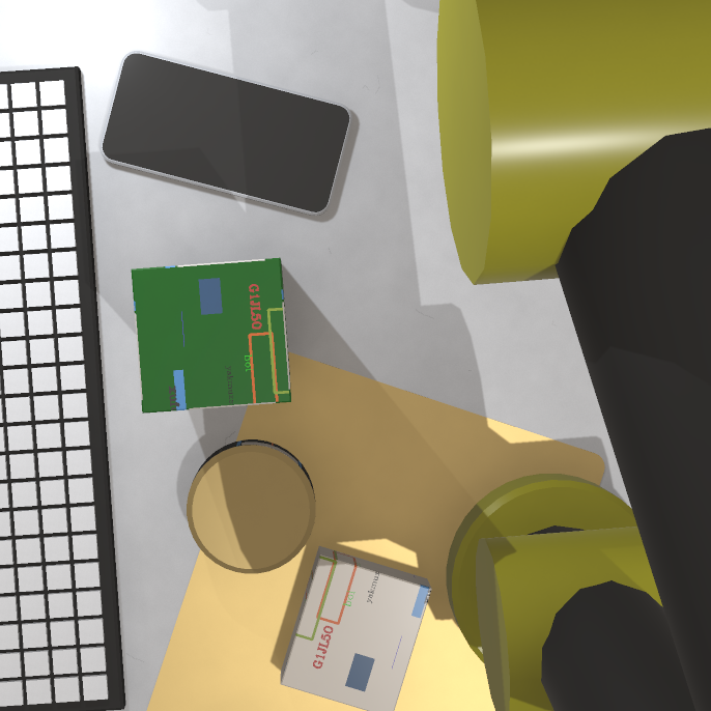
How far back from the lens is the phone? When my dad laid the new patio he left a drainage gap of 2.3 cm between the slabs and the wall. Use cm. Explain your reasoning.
Physical size ≈ 7.7 cm
Edges: (211, 189), (240, 77)
Apparent size = sqrt((240 - 211)^2 + (189 - 77)^2) = 116 px
Focal length ≈ 1190 px
Depth = focal length * physical size / apparent size = 1190 * 7.7 / 116 = 79.0 cm
